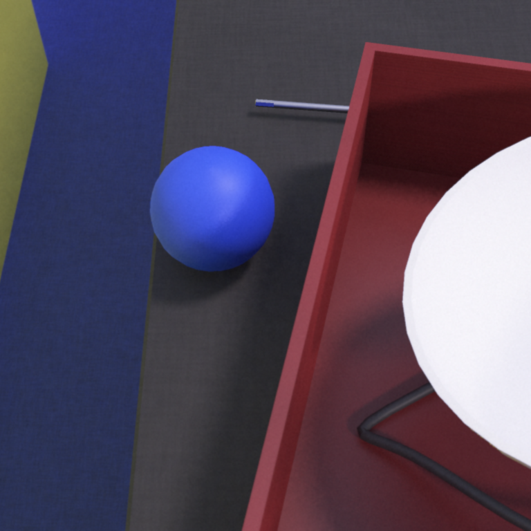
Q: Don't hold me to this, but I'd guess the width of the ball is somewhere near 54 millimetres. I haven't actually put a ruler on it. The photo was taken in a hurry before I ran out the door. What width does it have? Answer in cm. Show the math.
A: Depth ≈ 38.4 cm
Opposite edges: (168, 164), (256, 252)
Apparent size = √((256 - 168)² + (252 - 164)²) = 124 px
Focal length ≈ 870 px
True size = depth · apparent size / focal length = 38.4 · 124 / 870 = 5.5 cm
